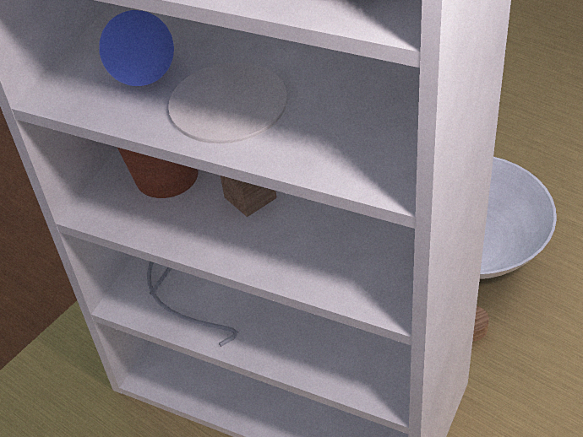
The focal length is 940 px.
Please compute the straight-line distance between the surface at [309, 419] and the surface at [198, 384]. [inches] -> 5.1 in.
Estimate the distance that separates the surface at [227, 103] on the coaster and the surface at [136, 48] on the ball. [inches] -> 3.1 in.
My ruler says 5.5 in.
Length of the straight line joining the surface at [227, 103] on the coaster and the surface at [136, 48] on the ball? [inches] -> 5.5 in.
